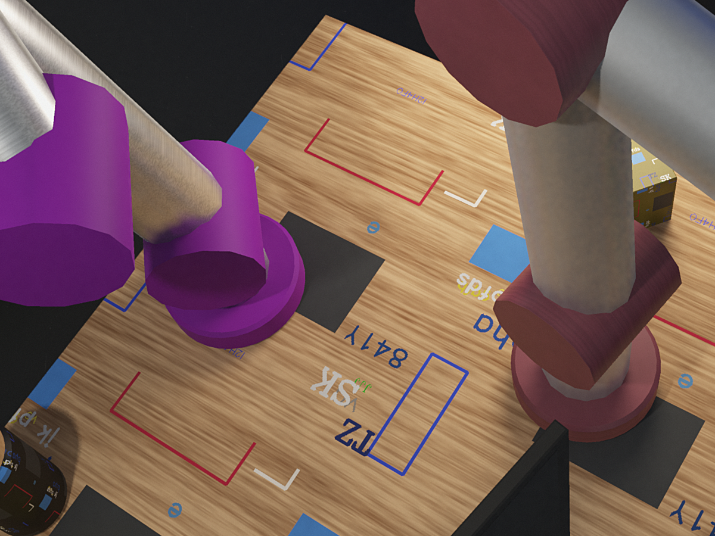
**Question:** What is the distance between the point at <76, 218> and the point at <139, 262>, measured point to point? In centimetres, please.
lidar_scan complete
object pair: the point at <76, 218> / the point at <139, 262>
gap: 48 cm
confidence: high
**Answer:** 48 cm.

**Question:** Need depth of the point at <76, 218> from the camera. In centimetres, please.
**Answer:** Approx. 68 cm.

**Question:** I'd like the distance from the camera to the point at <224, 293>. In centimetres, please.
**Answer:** Approx. 101 cm.

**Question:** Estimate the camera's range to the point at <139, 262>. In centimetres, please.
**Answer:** Approx. 116 cm.

